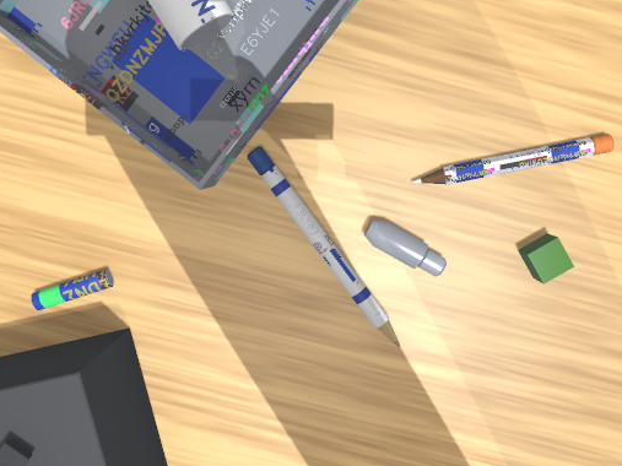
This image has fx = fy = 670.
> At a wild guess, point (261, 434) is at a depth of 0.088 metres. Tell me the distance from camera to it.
The scene depth at point (261, 434) is 0.387 metres.
